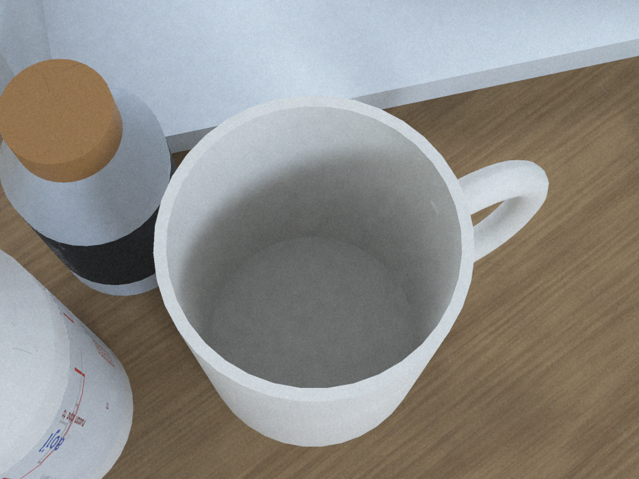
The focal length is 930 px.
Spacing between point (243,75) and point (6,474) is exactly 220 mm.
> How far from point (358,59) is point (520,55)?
77 mm
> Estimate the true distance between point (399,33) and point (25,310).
243 mm
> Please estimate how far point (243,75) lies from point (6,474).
220 mm
